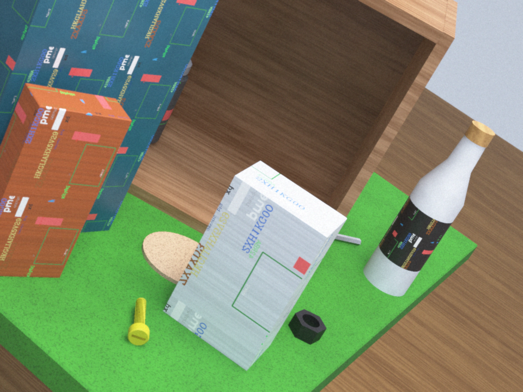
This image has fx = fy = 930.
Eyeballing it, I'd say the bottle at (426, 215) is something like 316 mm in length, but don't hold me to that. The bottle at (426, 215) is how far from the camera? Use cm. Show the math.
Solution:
Real size ≈ 23.6 cm
Opposite edges: (377, 288), (486, 125)
Size in the image = √((486 − 377)² + (288 − 125)²) = 196 px
Depth = focal length × real size / size in the image = 930 × 23.6 / 196 = 112.0 cm
